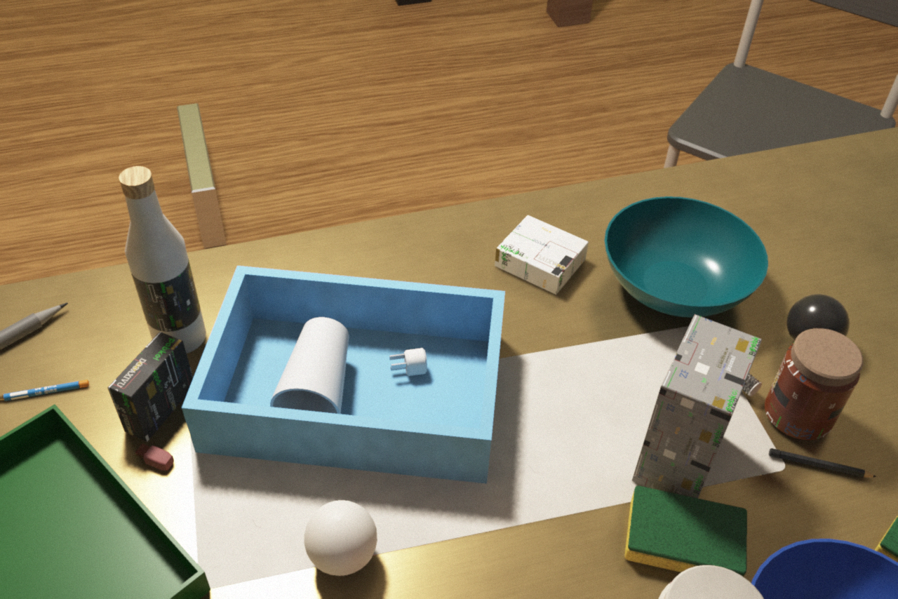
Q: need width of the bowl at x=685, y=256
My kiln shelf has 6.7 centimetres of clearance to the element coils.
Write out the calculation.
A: Depth ≈ 108.9 cm
Edge pixels: (604, 237), (764, 277)
Size in pixels = sqrt((764 - 604)^2 + (277 - 237)^2) = 165 px
Focal length ≈ 910 px
True size = depth * size in pixels / focal length = 108.9 * 165 / 910 = 19.7 cm
